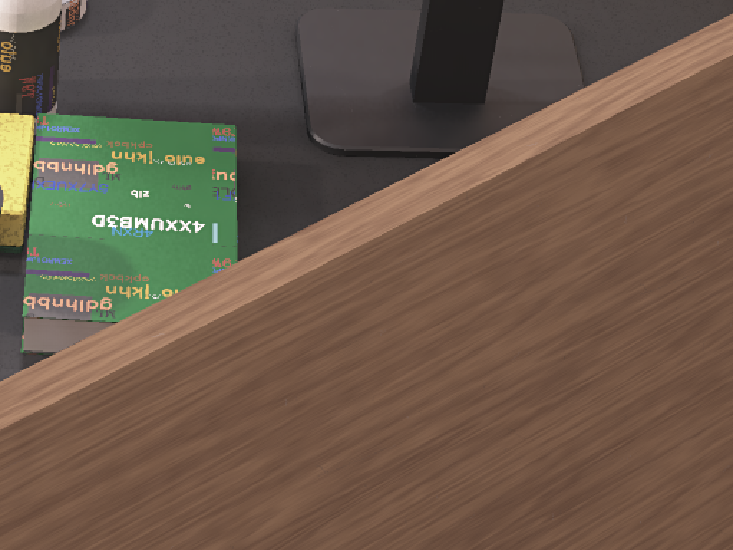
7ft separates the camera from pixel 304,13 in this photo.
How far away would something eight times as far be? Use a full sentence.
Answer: That would be 56ft.
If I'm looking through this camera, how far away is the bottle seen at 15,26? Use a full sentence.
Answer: In camera coordinates, the bottle seen at 15,26 has a depth of 6.3ft.
